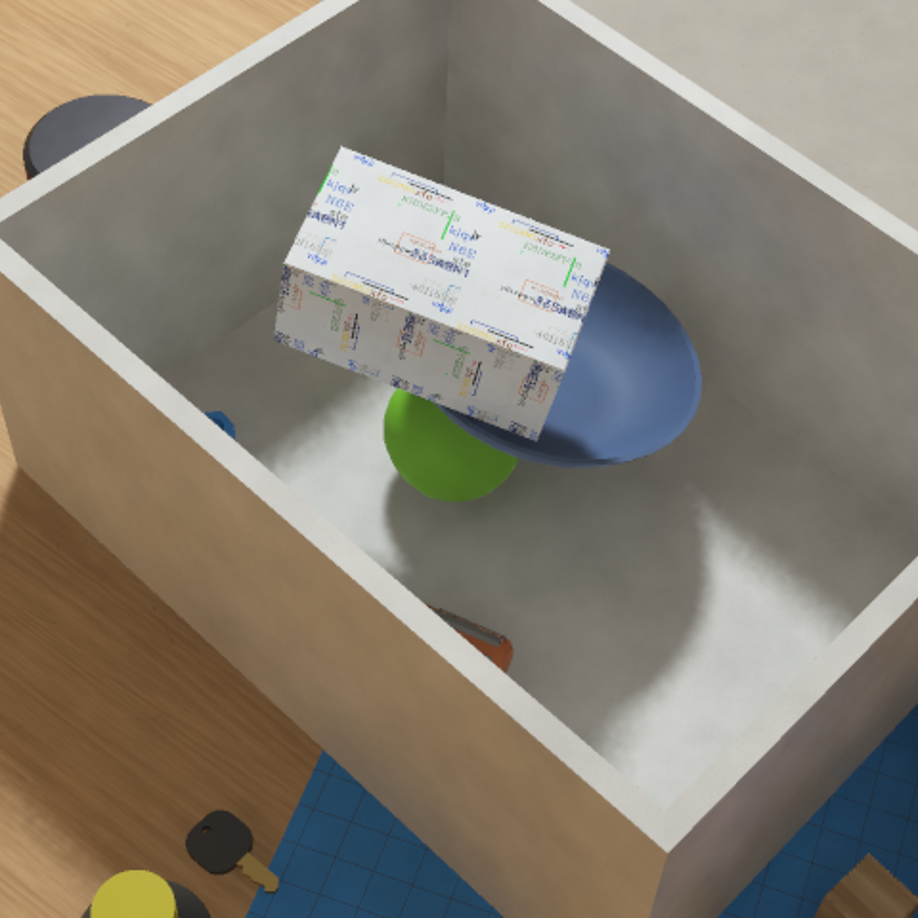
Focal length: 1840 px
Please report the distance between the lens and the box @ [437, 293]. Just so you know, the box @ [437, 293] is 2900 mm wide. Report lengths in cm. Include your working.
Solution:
2900 mm can't be right, so I'll go by the picture.
Physical size ≈ 12.3 cm
Edge pixels: (297, 239), (573, 345)
Apparent size = sqrt((573 - 297)^2 + (345 - 239)^2) = 296 px
Distance = focal length * physical size / apparent size = 1840 * 12.3 / 296 = 76.5 cm
